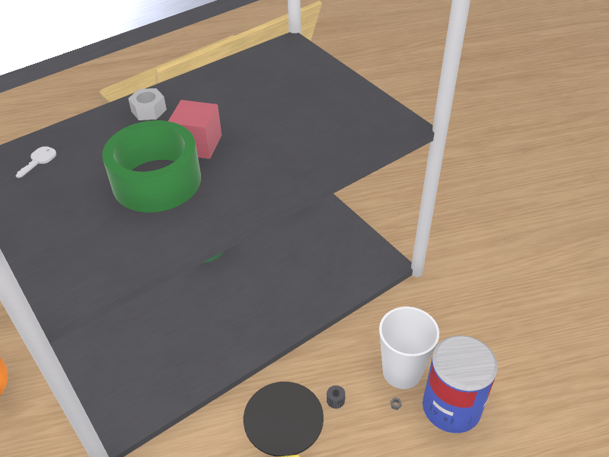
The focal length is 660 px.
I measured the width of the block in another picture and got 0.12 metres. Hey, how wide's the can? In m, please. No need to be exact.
I'd estimate 0.07 metres.
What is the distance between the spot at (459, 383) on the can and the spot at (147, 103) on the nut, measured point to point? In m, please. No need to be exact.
About 0.5 metres apart.
